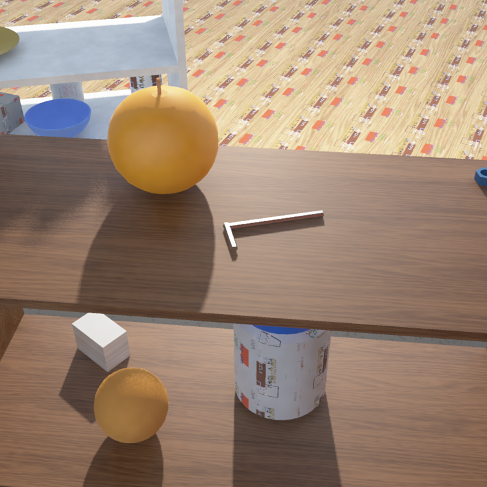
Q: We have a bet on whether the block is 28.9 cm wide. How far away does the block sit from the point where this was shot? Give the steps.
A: Physical span ≈ 5.2 cm
Endpoints: (78, 320), (125, 358)
Span in pixels = sqrt((125 - 78)^2 + (358 - 320)^2) = 60 px
Focal length ≈ 700 px
Distance from the camera = focal length * physical span / span in pixels = 700 * 5.2 / 60 = 60.7 cm
